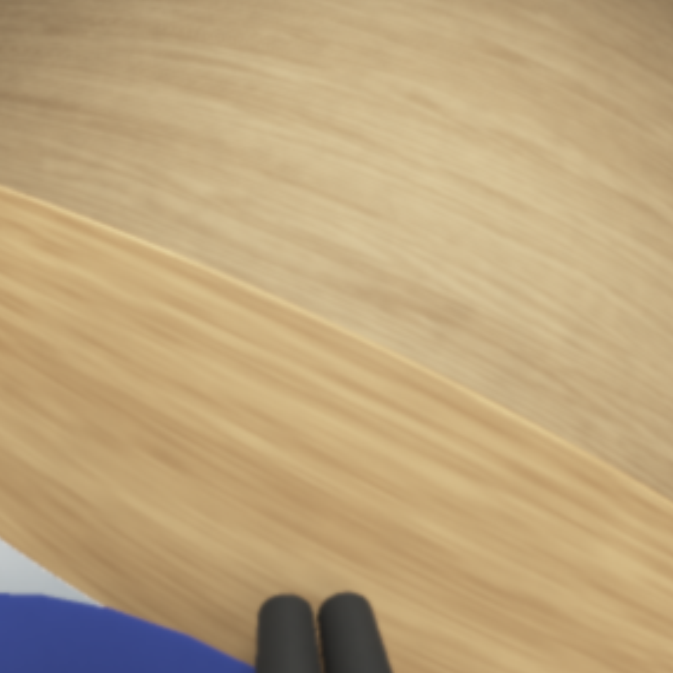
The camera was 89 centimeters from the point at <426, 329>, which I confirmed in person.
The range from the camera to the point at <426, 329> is 89 centimeters.
